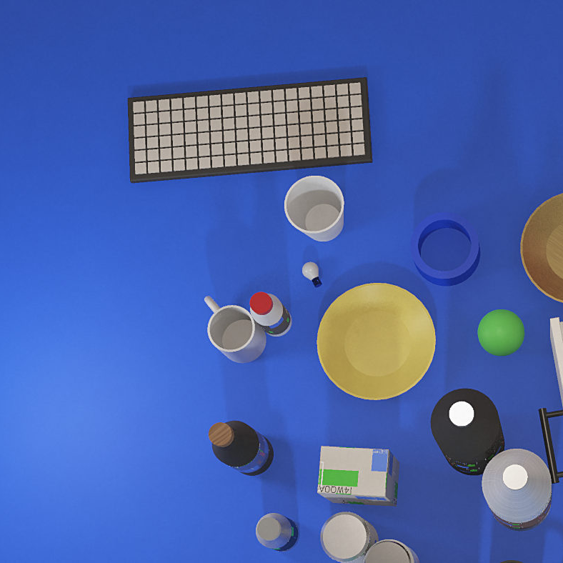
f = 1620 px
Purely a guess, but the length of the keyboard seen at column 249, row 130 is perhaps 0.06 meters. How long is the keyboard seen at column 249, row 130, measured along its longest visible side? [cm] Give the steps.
Distance from the camera ≈ 239.1 cm
Edges: (128, 140), (369, 119)
Size in the image = √((369 − 128)² + (140 − 119)²) = 242 px
Real size = distance from the camera × size in the image / focal length = 239.1 × 242 / 1620 = 35.7 cm
